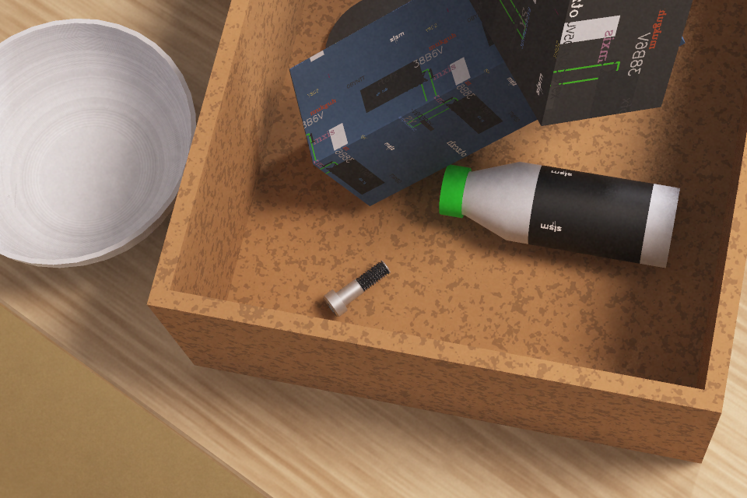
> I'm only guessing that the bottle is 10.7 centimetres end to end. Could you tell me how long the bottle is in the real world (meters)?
0.134 m
